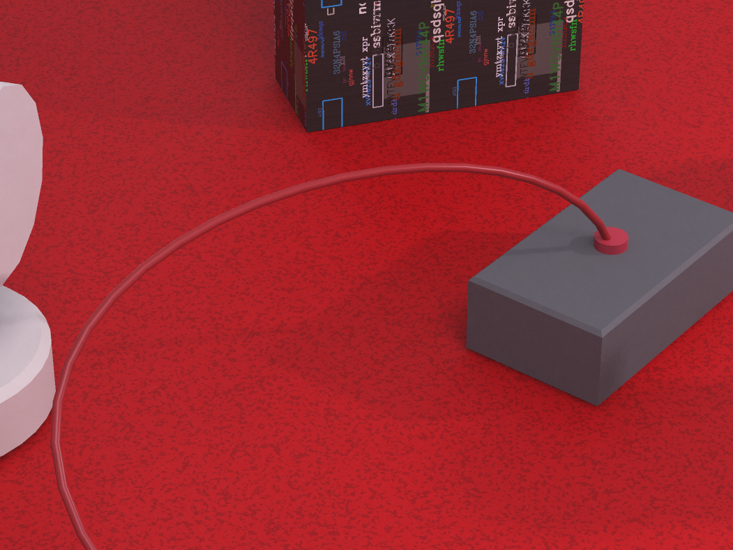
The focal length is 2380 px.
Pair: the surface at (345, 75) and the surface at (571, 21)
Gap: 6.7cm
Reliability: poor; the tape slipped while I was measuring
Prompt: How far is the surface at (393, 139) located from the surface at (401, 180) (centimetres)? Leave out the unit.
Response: 4.1

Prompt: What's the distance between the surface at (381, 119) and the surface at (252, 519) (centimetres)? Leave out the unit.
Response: 33.5

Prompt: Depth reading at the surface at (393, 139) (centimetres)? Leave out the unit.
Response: 125.4

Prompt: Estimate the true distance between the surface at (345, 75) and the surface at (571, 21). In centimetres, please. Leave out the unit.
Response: 12.7

